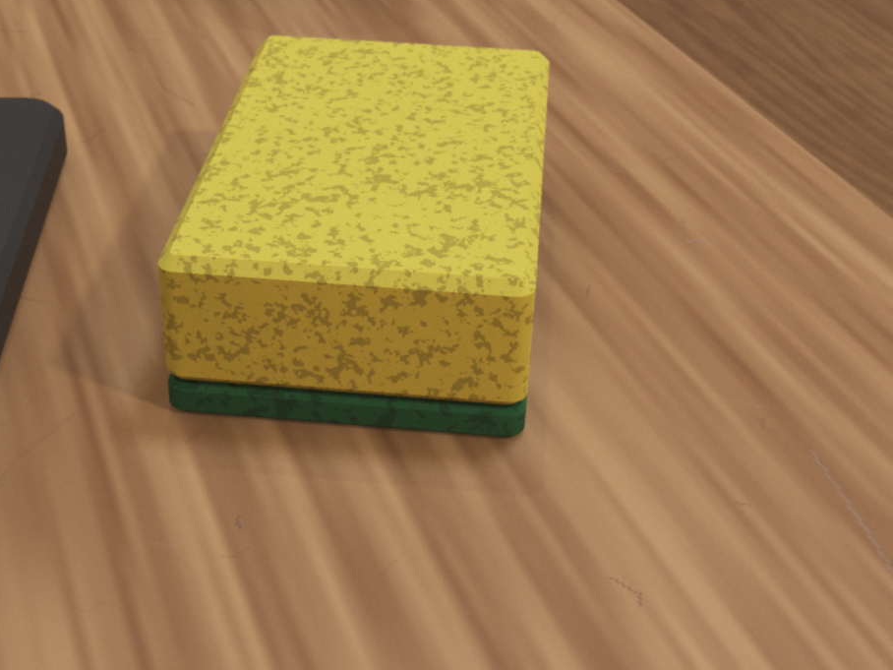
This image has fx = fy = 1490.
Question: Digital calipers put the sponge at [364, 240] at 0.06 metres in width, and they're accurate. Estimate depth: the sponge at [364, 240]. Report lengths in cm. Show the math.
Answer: Actual span = 6.0 cm (given)
Opposite edges: (176, 222), (537, 244)
Span in the image = √((537 - 176)² + (244 - 222)²) = 362 px
Distance from the camera = focal length · actual span / span in the image = 1490 · 6.0 / 362 = 24.7 cm
